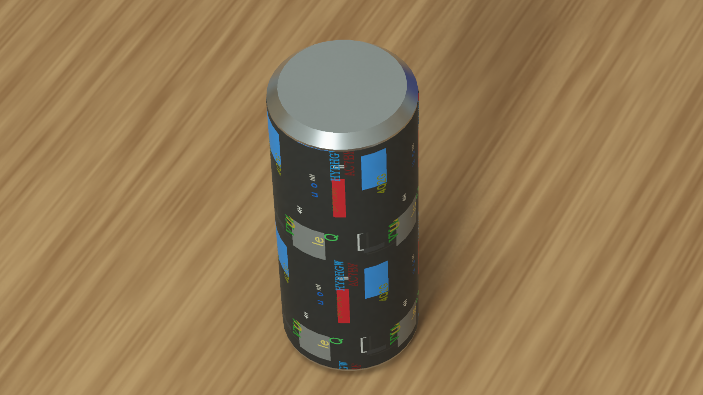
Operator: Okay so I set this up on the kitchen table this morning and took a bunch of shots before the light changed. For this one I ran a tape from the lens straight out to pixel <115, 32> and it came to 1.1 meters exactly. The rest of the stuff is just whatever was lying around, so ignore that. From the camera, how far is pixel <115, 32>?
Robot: The camera is 1.1 meters from pixel <115, 32>.
